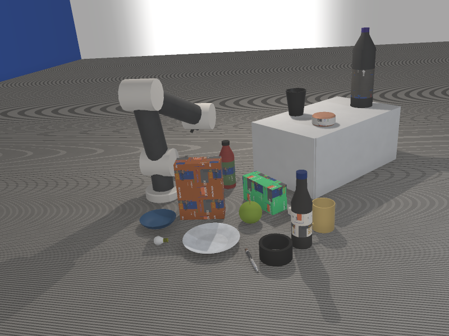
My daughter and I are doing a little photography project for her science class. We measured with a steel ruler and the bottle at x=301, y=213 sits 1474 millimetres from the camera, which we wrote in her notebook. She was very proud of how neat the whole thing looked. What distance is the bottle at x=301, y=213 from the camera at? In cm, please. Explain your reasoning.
Distance from the camera ≈ 147.4 cm (given)
There's nothing to calculate: the depth is 147.4 cm.
